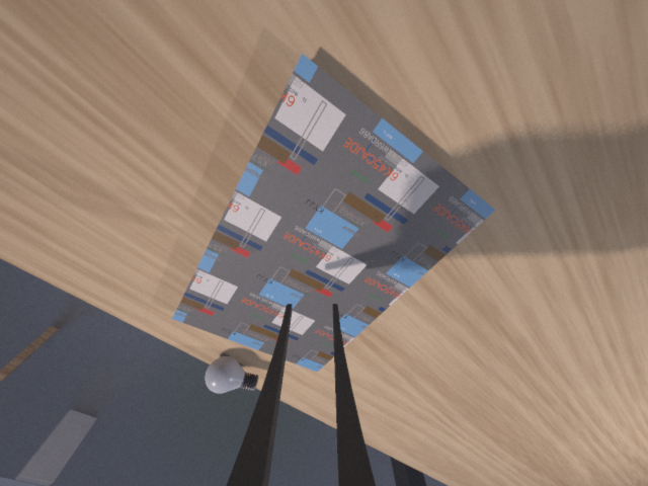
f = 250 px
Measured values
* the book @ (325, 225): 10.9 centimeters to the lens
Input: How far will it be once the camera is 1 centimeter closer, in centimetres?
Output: 9.9 centimeters
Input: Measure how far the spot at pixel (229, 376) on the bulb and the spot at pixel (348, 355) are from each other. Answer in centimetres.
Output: 7.9 centimeters
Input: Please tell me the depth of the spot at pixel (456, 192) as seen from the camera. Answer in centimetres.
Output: 10.2 centimeters
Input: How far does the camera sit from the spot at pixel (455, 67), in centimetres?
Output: 8.6 centimeters
